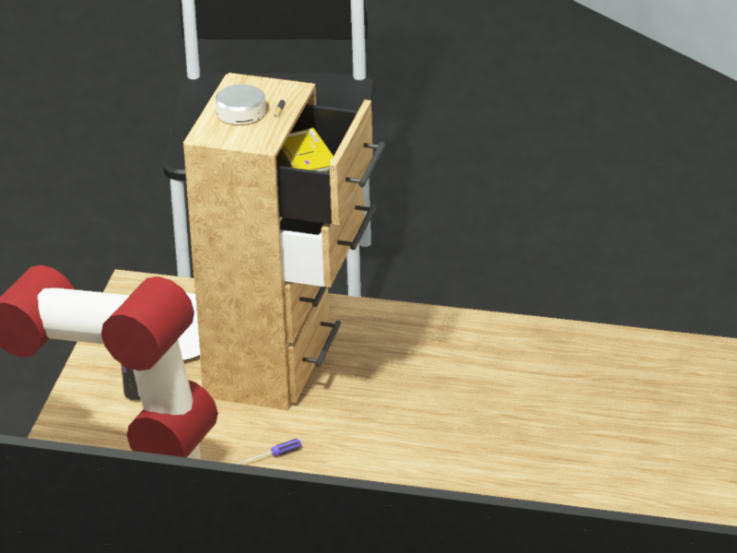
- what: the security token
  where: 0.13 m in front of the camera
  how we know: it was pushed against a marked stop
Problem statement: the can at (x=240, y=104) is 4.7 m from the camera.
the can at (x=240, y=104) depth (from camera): 4.7 m
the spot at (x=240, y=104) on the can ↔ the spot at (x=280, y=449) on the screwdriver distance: 0.6 m
